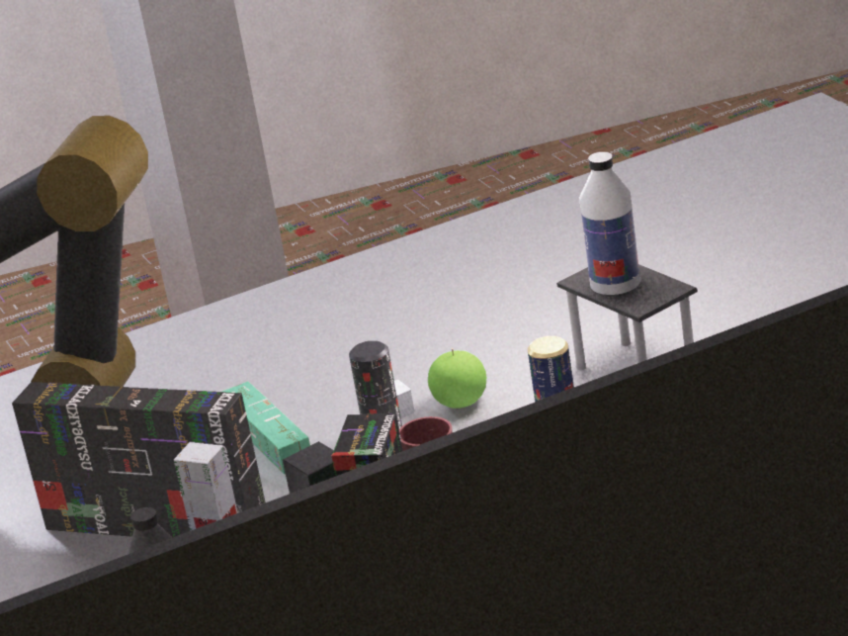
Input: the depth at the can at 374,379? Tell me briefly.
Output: Estimated at 9.9 feet.
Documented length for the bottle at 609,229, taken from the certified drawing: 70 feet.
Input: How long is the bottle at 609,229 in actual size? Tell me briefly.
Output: Roughly 0.6 feet. The 70 feet figure must have the wrong number or unit.
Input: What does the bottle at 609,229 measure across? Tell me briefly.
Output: Maybe 0.2 feet.
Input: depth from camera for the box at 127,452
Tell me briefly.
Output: I'd estimate 9.5 feet.
